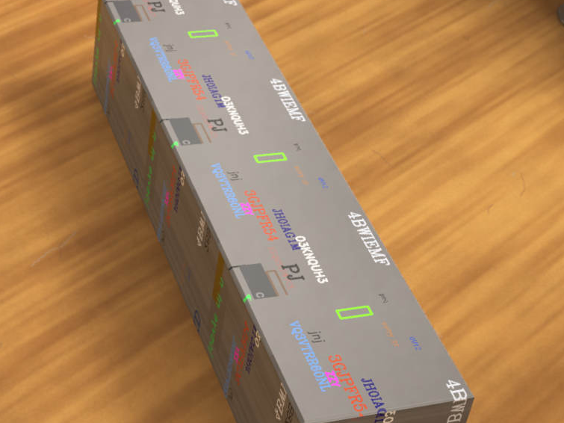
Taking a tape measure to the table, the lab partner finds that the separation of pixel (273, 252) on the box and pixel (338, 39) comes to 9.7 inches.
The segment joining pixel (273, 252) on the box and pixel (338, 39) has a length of 9.7 inches.
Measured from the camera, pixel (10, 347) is 21.7 inches away.
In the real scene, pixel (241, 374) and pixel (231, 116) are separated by 4.8 inches, point to point.
